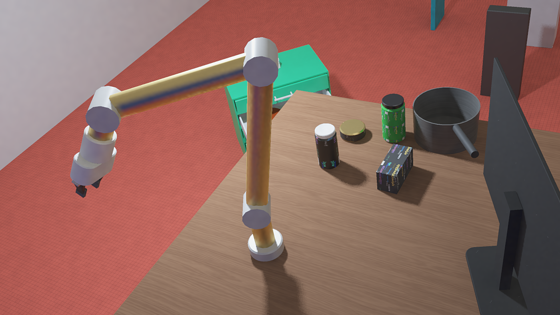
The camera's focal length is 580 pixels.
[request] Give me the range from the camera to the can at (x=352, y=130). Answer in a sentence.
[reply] It's roughly 1.88 m from the lens.
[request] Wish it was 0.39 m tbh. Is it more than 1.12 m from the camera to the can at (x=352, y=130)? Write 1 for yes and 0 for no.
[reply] 1
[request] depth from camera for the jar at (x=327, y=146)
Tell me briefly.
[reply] Estimated at 1.74 m.
